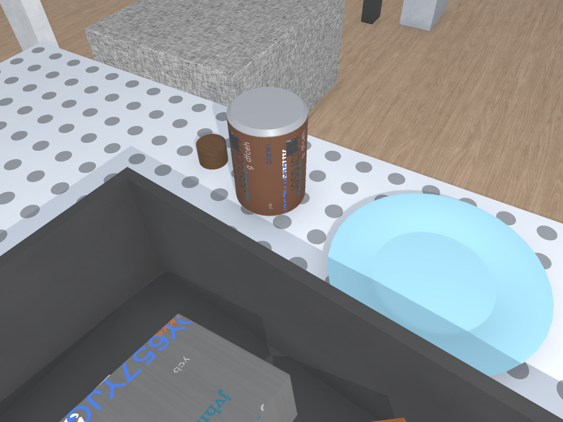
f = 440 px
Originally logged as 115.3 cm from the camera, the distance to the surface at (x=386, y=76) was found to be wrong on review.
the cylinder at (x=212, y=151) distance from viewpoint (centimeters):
48.8
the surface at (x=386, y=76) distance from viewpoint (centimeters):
177
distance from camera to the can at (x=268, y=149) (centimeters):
38.5
